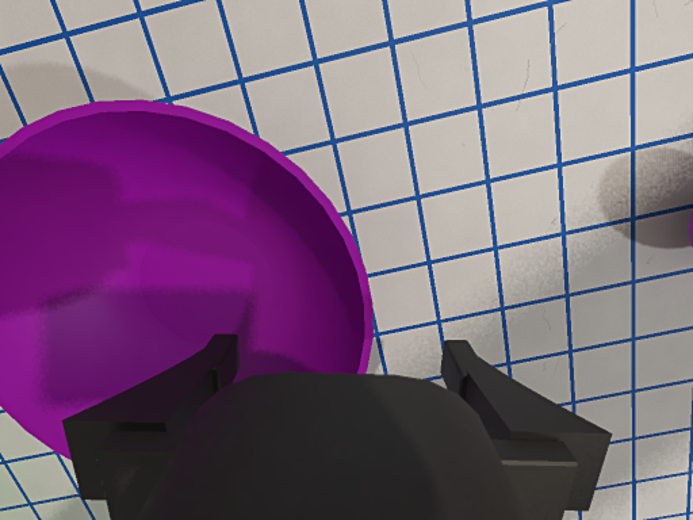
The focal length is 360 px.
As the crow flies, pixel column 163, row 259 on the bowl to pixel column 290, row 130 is 0.079 m.
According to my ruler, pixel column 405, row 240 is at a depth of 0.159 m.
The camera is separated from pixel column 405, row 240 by 0.159 m.
